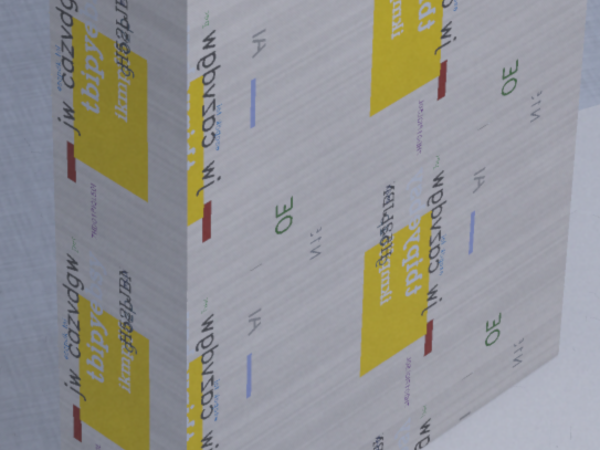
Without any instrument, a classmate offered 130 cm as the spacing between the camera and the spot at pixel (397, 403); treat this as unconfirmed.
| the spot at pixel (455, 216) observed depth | 117.7 cm. |
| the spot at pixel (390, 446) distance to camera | 121.2 cm. |
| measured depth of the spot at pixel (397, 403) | 120.3 cm. |
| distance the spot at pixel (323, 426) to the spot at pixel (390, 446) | 4.5 cm. |
